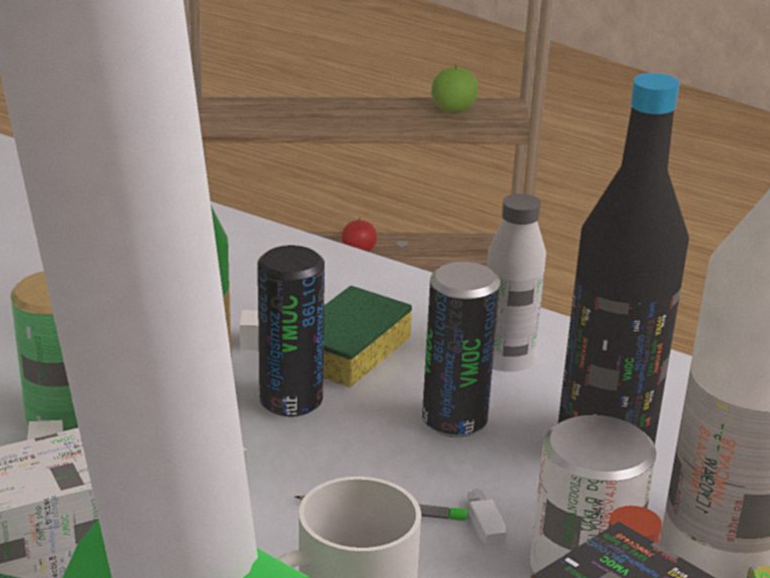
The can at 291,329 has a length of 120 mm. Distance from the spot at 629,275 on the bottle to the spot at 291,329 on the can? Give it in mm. 227 mm.
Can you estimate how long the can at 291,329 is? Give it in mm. 120 mm.
